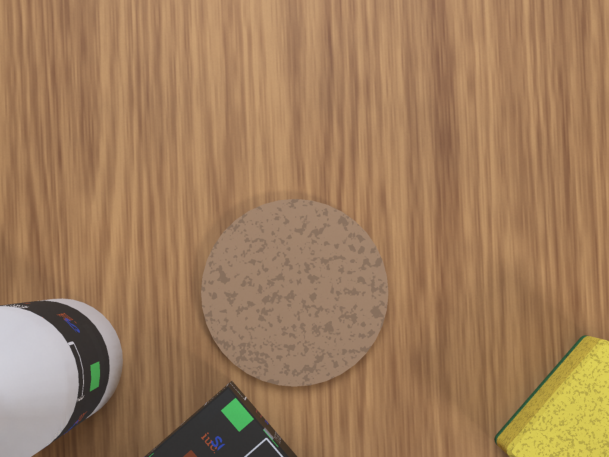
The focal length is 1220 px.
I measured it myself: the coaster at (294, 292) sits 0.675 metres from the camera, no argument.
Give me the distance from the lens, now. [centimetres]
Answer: 67.5
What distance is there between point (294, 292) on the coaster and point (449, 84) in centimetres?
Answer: 14.5
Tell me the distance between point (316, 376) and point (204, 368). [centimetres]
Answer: 6.2
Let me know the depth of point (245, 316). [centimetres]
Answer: 67.5
